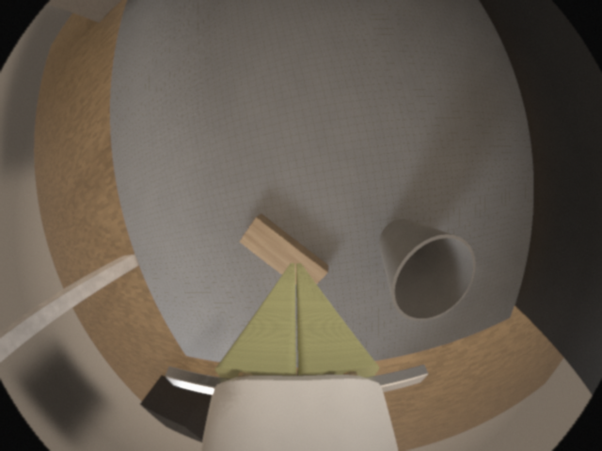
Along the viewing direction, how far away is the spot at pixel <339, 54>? 208mm
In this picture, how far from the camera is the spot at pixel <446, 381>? 1169mm
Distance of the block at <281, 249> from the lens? 263mm
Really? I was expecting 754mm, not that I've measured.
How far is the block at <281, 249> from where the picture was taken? 263mm
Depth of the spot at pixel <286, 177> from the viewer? 261mm
